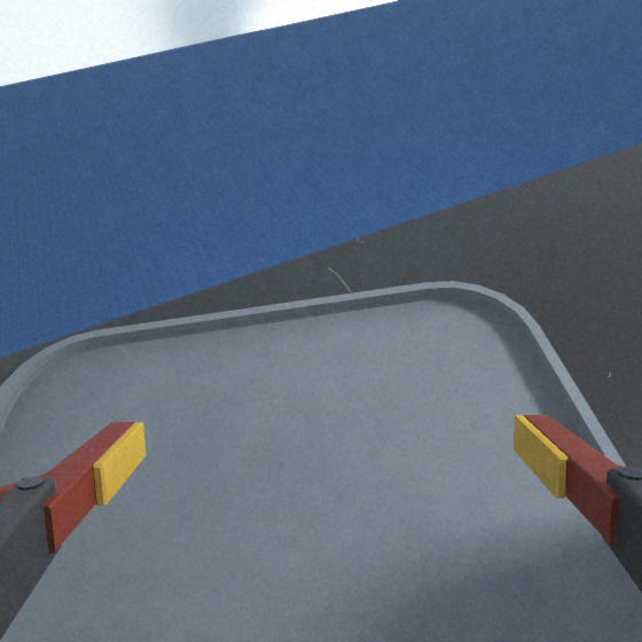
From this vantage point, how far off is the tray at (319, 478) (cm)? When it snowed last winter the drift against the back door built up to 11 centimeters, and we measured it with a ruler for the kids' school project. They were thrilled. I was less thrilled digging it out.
23.4 centimeters
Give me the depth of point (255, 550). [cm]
21.3 centimeters
